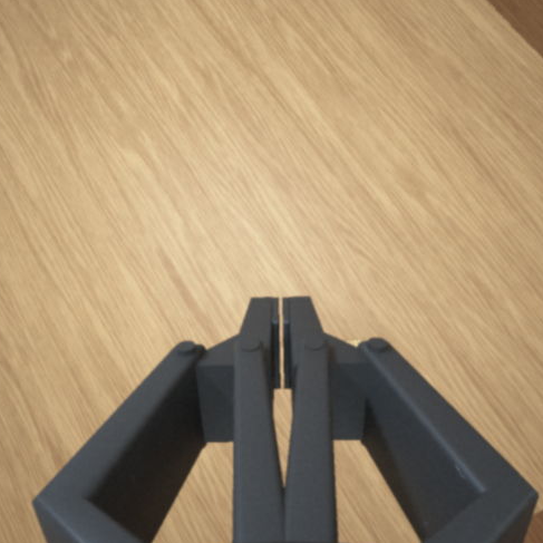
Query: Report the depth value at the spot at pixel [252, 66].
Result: 40.1 centimeters
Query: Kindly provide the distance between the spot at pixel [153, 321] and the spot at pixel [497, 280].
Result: 32.1 centimeters
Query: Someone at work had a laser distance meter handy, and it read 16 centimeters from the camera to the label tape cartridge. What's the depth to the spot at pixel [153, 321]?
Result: 38.3 centimeters
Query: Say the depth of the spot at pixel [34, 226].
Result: 41.9 centimeters
